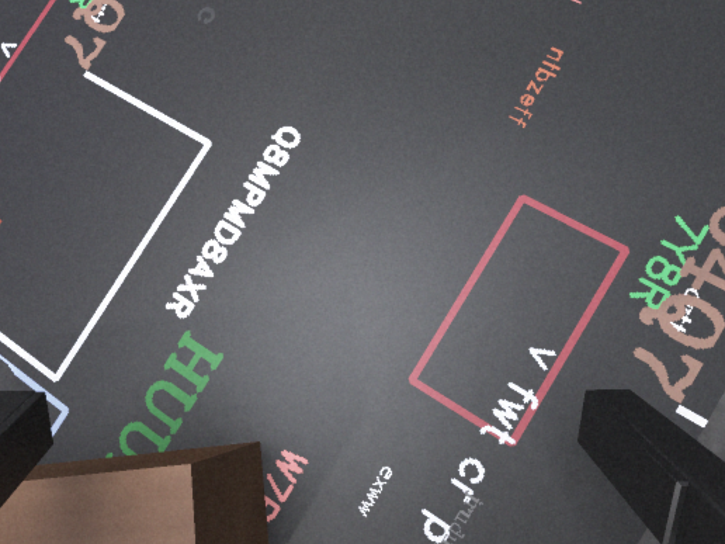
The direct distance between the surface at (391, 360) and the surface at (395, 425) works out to 1.6 cm.
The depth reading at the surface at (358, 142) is 14.9 cm.
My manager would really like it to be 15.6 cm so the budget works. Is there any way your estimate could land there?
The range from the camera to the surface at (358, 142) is 14.9 cm.
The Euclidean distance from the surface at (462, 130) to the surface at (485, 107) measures 0.8 cm.
